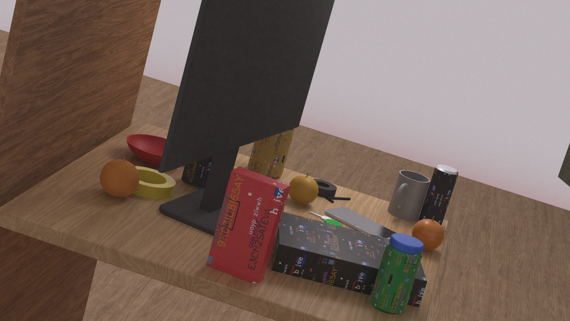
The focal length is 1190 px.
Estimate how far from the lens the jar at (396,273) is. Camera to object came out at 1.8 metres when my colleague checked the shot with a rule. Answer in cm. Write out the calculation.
Depth = 180.0 cm (as stated)
Answer: 180.0 cm
